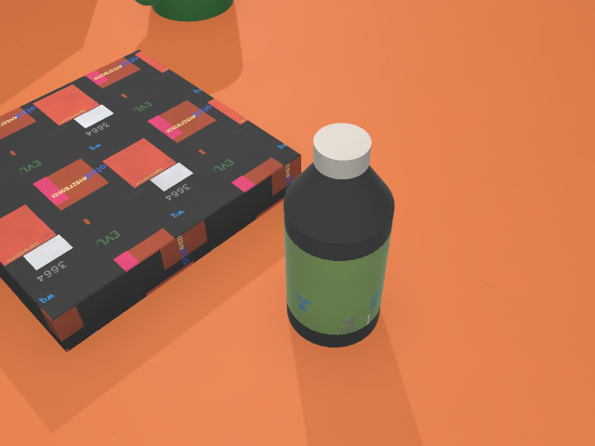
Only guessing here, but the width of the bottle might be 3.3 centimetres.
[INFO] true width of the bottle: 6 centimetres.
